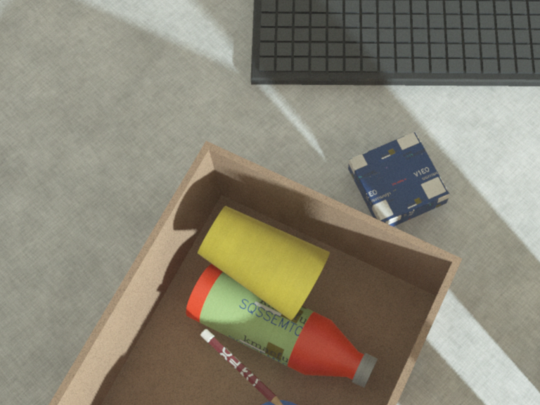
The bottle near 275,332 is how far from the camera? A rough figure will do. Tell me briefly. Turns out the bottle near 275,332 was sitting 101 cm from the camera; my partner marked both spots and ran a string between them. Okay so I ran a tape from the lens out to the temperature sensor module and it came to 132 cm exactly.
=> The camera is 101 cm from the bottle near 275,332.
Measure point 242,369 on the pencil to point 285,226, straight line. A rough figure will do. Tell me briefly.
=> It comes to 21 cm.
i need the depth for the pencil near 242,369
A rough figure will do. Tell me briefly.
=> 99 cm.
